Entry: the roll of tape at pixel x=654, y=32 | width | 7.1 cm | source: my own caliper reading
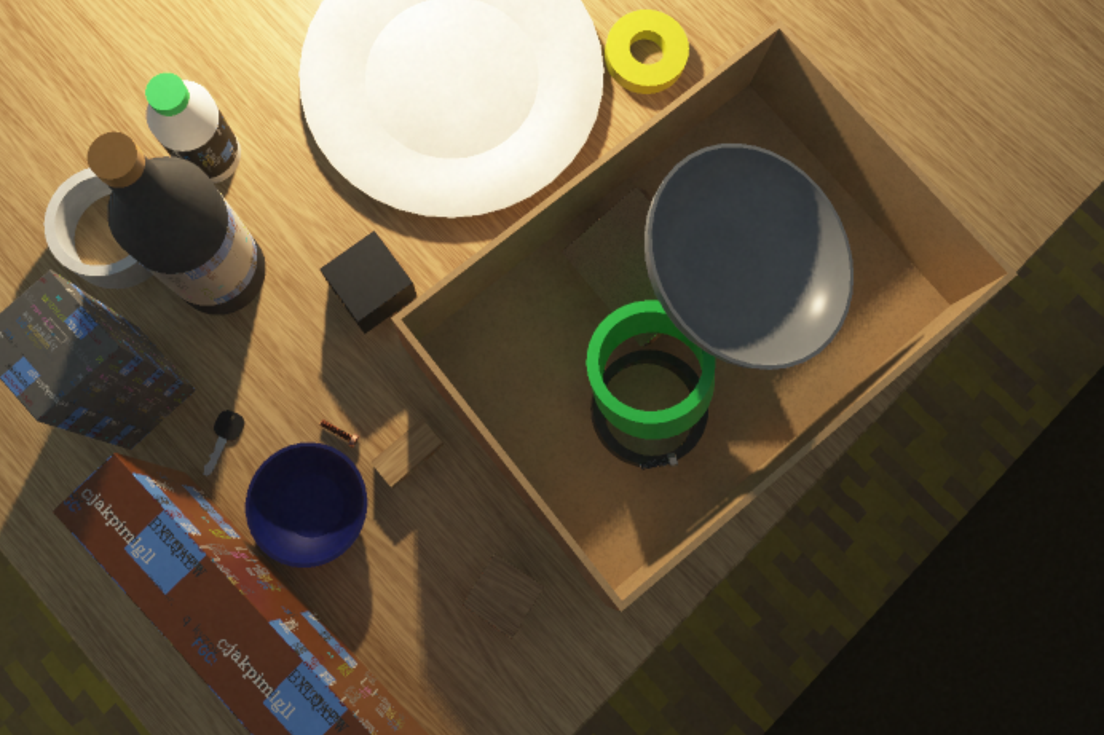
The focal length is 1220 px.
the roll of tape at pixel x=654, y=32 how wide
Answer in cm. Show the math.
Actual size: about 7.1 cm (given)
There's nothing to calculate: the width is 7.1 cm.
